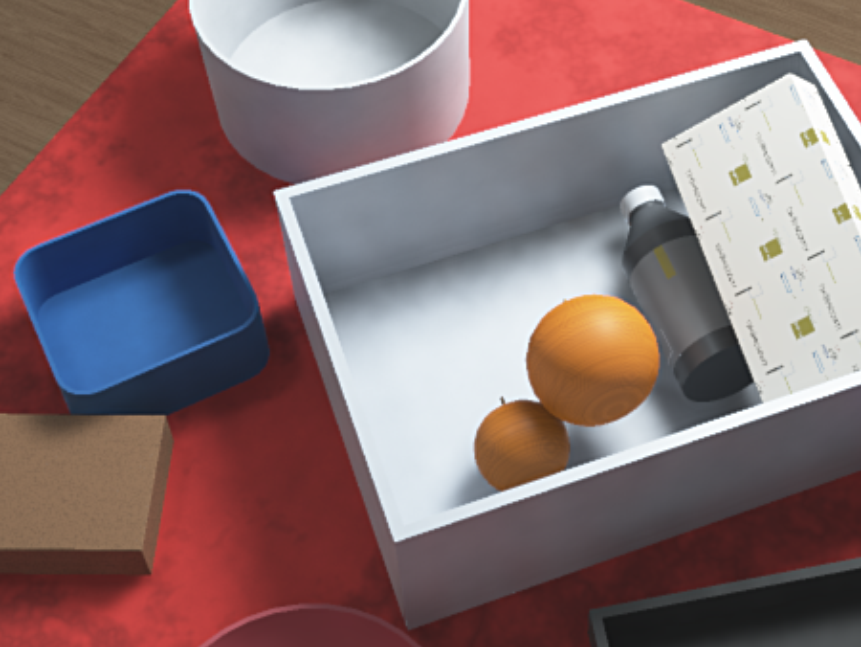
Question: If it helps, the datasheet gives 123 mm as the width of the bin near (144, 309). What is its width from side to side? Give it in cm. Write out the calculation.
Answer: Physical size ≈ 12.3 cm, as given
So the width is 12.3 cm.
